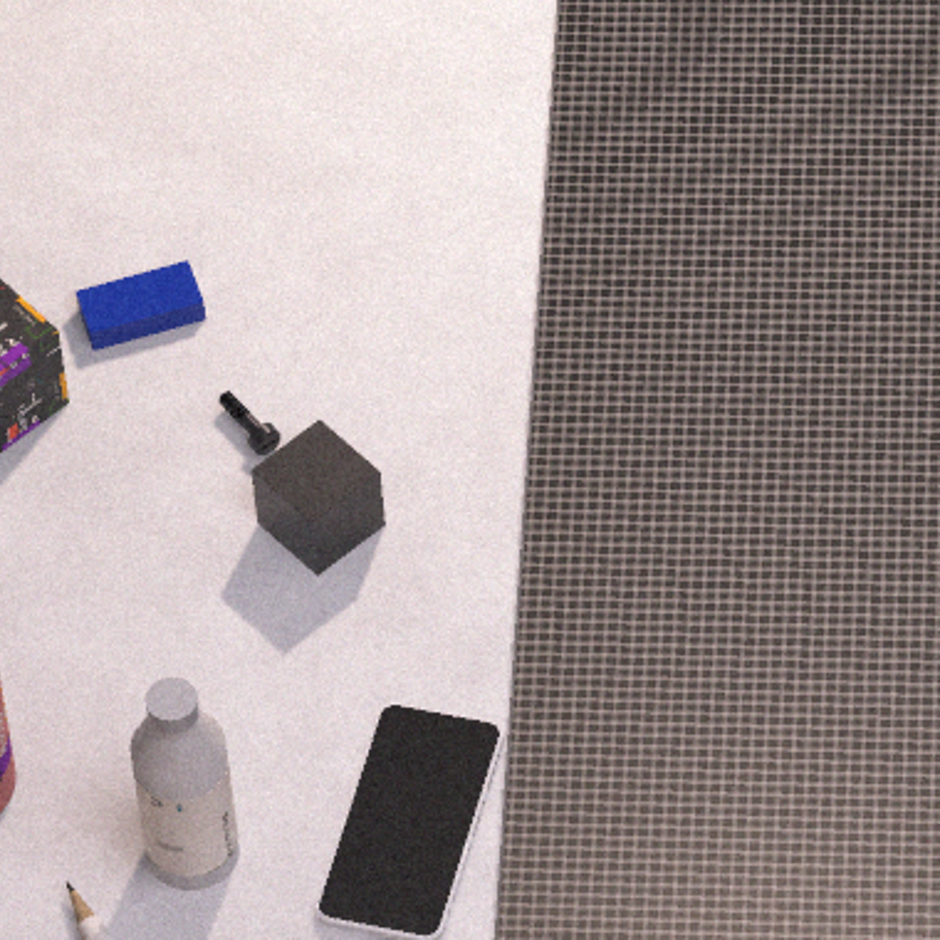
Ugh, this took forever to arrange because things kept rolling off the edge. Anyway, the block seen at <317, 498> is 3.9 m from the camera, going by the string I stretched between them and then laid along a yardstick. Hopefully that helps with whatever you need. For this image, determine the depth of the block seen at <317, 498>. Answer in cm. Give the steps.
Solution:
Distance = 390.0 cm (given)
Answer: 390.0 cm
